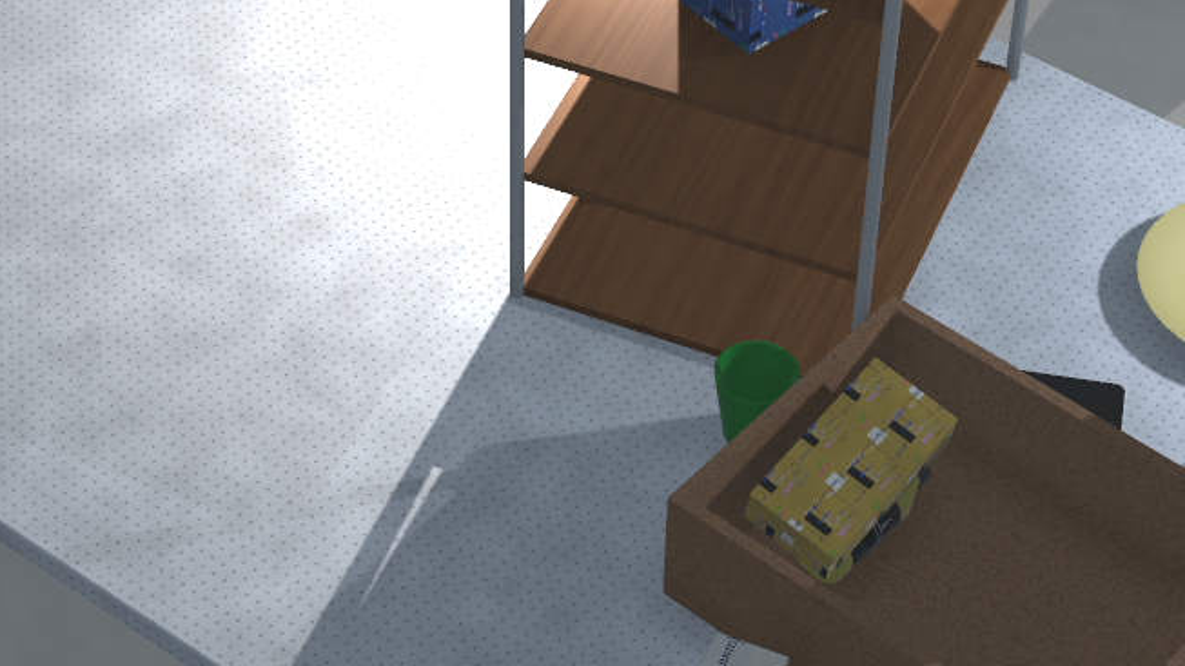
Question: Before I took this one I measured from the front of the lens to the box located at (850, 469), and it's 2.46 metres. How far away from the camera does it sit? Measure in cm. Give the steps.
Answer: Distance ~ 246.0 cm, as given
So the depth is 246.0 cm.
